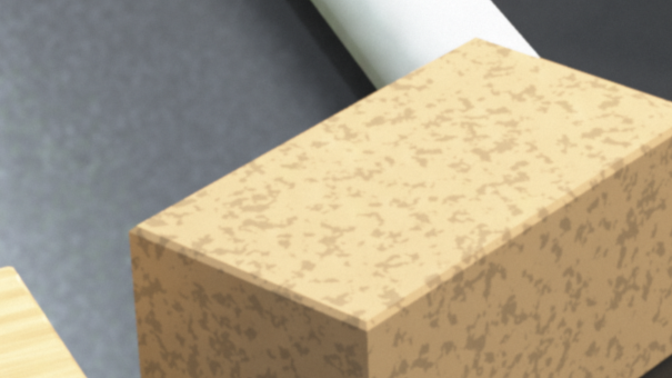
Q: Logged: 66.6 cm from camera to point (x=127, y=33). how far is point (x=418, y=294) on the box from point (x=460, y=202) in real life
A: around 2.9 cm
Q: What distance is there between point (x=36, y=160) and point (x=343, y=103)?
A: around 6.7 cm
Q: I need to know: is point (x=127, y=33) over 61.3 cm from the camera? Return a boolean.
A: true
